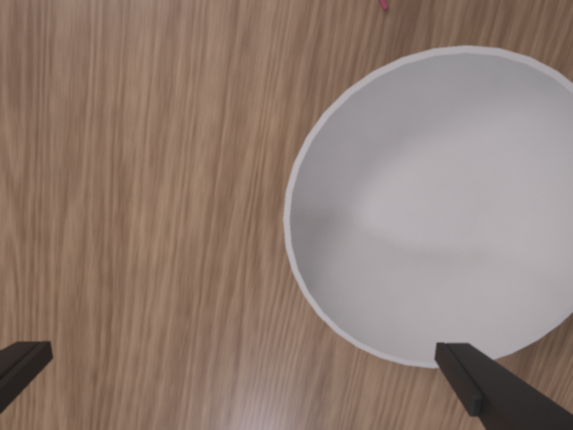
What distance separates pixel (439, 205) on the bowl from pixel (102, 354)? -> 24.3 cm
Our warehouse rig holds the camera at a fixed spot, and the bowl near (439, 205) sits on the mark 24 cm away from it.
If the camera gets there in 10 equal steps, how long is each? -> 2.4 cm
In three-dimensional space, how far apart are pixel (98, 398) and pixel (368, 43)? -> 32.2 cm
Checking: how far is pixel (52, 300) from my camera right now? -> 27.7 cm
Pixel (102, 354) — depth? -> 28.5 cm
